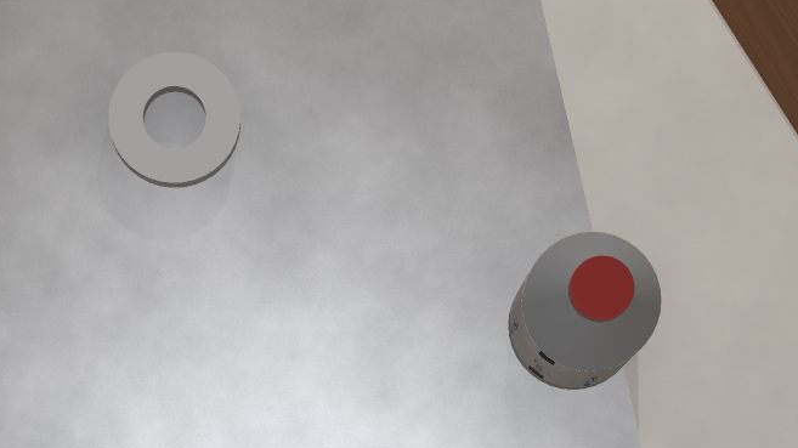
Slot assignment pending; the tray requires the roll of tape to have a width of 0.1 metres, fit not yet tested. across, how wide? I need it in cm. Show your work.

Distance from the camera ≈ 208.5 cm
Edge pixels: (108, 120), (239, 120)
Size in pixels = 239 - 108 = 131 px
Focal length ≈ 4110 px
True size = distance from the camera · size in pixels / focal length = 208.5 · 131 / 4110 = 6.6 cm
